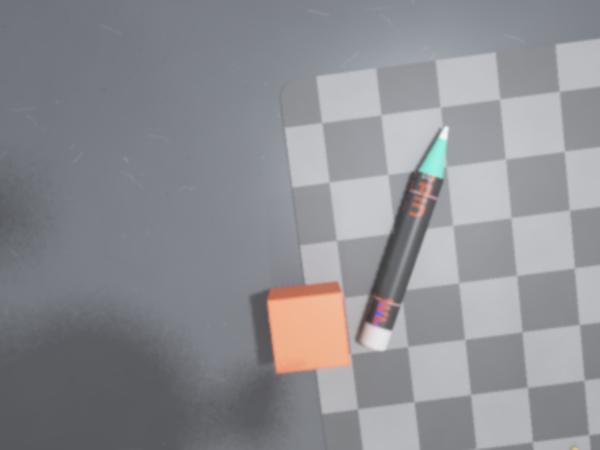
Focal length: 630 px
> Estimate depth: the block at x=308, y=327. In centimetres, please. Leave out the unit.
32.2
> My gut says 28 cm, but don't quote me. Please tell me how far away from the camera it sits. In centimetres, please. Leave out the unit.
32.2
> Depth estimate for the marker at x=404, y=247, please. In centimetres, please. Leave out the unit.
34.3
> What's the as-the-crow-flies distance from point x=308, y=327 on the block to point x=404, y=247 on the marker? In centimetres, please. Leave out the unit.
6.9
